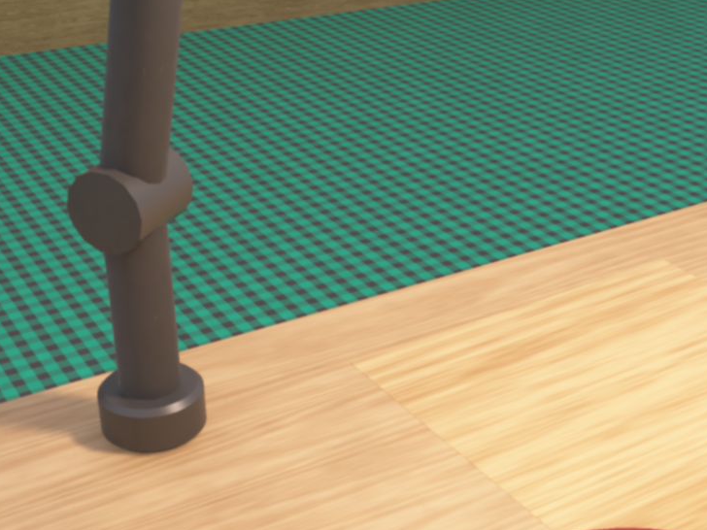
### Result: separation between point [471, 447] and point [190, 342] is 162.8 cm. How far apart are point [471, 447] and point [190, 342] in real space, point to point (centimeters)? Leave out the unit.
162.8

